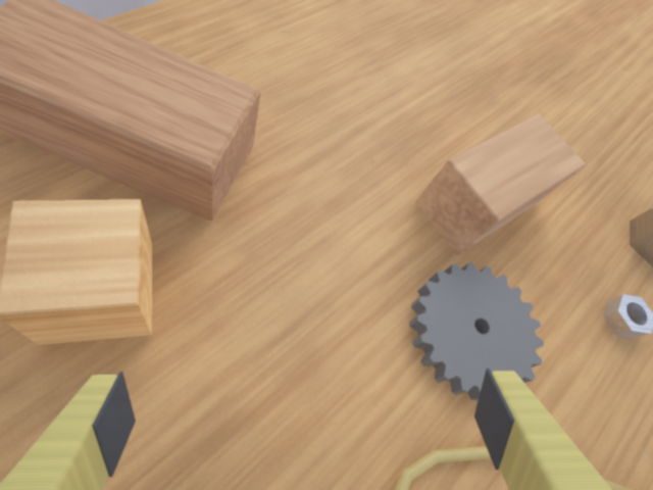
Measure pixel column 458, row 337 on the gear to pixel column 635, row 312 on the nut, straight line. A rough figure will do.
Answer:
Around 9 centimeters.
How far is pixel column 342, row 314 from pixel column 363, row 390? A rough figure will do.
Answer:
3 centimeters or so.
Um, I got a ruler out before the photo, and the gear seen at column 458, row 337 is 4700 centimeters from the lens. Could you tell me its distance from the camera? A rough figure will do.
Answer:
Roughly 16 centimeters. The 4700 centimeters figure must have the wrong number or unit.
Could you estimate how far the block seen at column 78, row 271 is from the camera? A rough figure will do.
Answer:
Depth: 12 centimeters.
